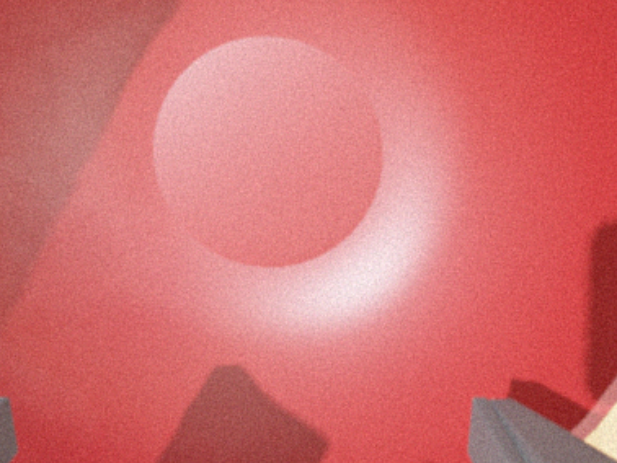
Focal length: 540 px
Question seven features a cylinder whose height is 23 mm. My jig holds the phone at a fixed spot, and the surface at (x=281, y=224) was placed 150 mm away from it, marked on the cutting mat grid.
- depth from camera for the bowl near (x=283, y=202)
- The camera is 148 mm from the bowl near (x=283, y=202).
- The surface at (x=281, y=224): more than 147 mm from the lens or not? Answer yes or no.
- Yes.
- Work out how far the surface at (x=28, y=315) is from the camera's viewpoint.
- It's 129 mm away.
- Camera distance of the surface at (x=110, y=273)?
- That's 145 mm.
